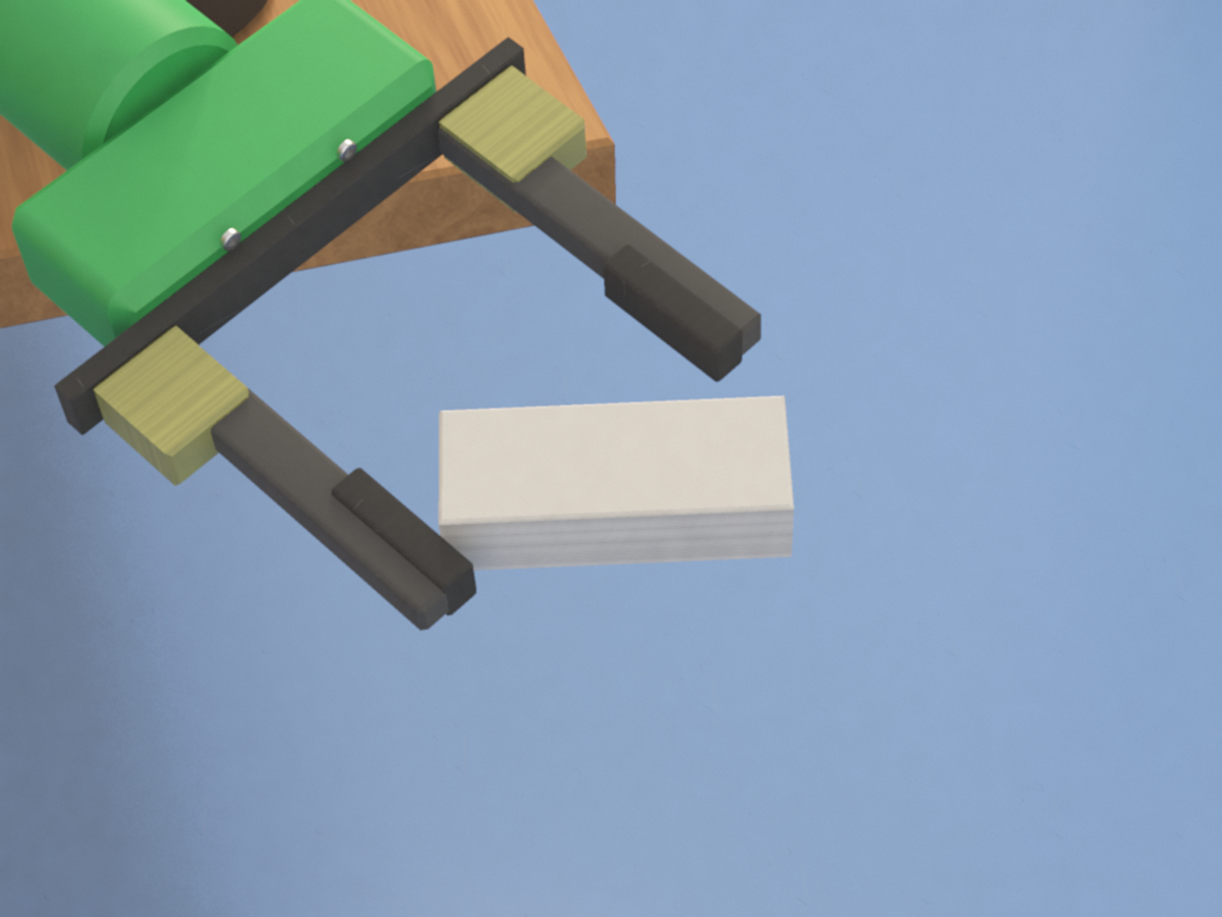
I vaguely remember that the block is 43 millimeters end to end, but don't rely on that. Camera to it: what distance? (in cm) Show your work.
Real size ≈ 7.1 cm
Edge pixels: (439, 491), (790, 476)
Apparent size = sqrt((790 - 439)^2 + (491 - 476)^2) = 351 px
Focal length ≈ 2620 px
Distance = focal length * real size / apparent size = 2620 * 7.1 / 351 = 53.0 cm
